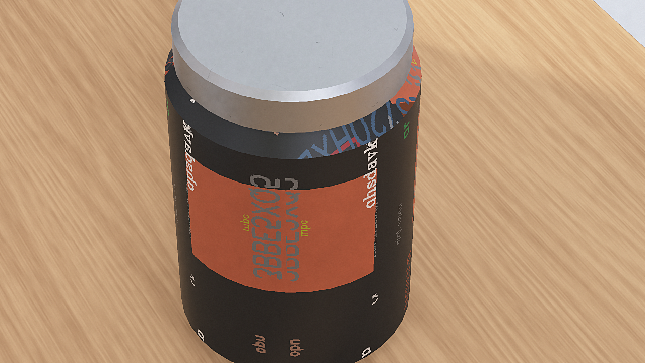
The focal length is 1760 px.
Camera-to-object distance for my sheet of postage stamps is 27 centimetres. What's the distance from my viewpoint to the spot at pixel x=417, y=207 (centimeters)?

60.1 centimetres

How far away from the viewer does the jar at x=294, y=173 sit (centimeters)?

48 centimetres

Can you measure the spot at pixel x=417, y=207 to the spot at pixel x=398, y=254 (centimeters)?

7.4 centimetres

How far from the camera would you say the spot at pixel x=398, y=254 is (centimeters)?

52.8 centimetres

